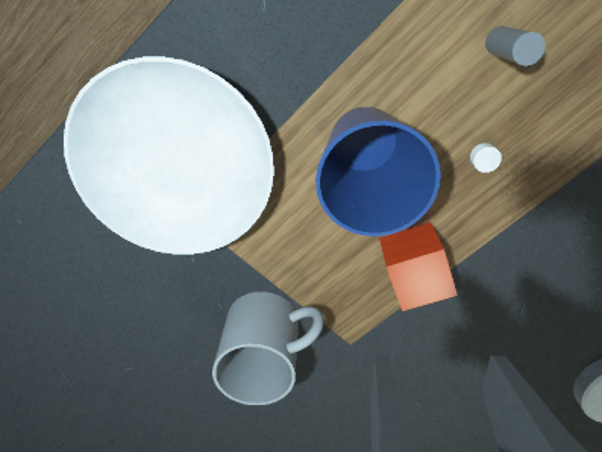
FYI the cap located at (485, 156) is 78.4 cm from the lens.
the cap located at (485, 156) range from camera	78.4 cm
